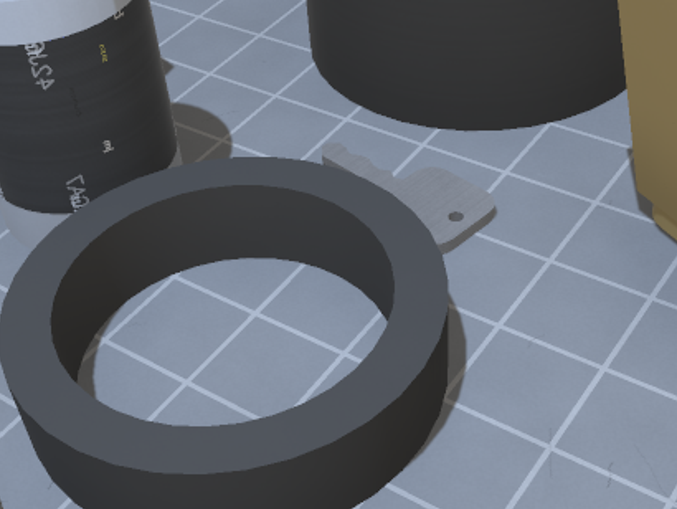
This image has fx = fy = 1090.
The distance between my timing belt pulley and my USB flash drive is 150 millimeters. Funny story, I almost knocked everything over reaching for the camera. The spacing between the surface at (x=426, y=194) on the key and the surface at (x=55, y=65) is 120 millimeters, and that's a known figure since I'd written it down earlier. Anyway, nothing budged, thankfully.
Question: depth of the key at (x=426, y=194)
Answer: 346 millimeters

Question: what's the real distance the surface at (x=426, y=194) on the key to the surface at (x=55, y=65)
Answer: 120 millimeters

